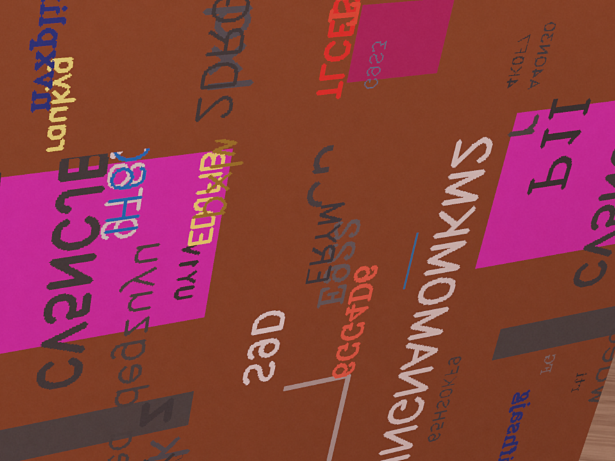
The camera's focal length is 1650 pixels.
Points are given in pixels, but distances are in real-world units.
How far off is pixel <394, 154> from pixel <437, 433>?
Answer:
9.2 cm
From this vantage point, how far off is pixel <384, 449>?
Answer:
40.6 cm
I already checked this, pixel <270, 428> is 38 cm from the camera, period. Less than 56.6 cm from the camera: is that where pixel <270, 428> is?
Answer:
Yes
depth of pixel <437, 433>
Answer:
41.3 cm
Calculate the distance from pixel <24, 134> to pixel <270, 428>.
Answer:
11 cm
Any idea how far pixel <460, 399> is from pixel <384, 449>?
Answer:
2.3 cm
